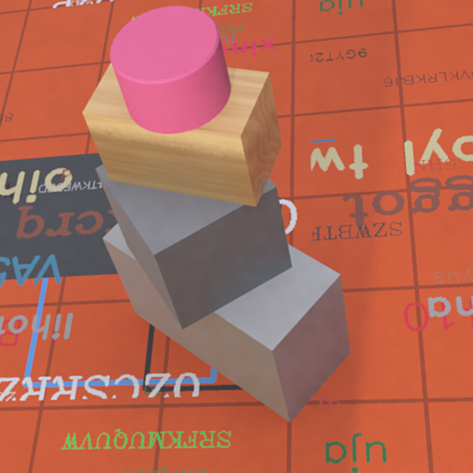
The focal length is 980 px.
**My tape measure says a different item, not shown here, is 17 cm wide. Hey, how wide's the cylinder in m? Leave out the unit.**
0.031

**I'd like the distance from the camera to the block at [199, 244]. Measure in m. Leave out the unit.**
0.312

